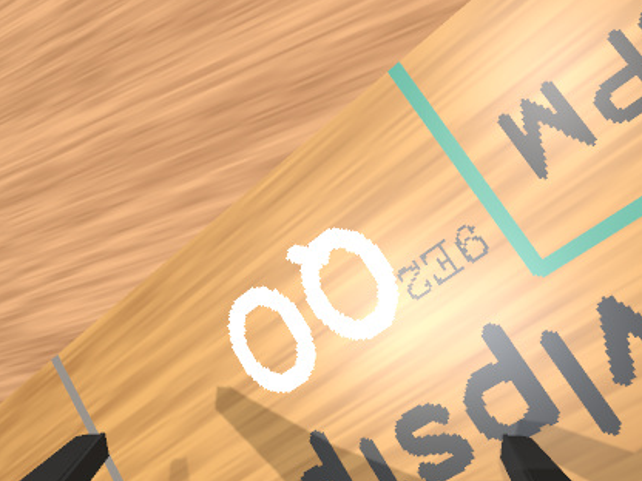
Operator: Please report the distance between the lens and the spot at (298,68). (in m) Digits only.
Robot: 0.134
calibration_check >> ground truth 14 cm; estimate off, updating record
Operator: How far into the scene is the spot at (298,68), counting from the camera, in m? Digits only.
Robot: 0.14
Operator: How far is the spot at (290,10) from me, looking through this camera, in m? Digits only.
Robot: 0.142
